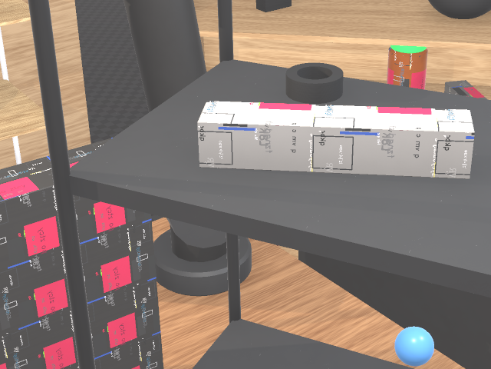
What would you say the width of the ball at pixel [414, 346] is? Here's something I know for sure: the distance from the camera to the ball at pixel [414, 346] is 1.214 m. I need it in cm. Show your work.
Depth = 121.4 cm (given)
Opposite edges: (400, 332), (427, 360)
Size in the image = √((427 - 400)² + (360 - 332)²) = 39 px
Focal length ≈ 900 px
True size = depth · size in the image / focal length = 121.4 · 39 / 900 = 5.3 cm
